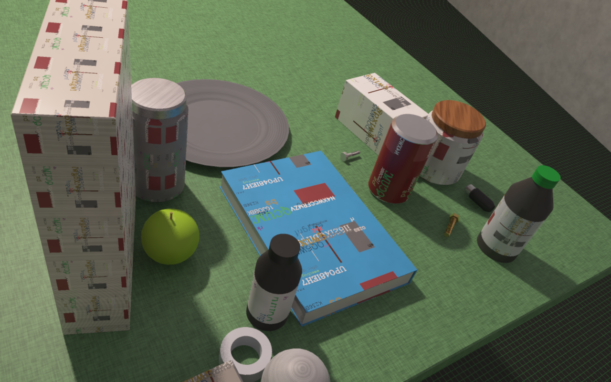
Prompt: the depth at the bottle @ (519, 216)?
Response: about 0.649 m

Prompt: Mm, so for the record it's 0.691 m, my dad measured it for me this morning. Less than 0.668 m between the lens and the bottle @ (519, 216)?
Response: no

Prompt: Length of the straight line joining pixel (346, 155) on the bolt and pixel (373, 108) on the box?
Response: about 0.095 m

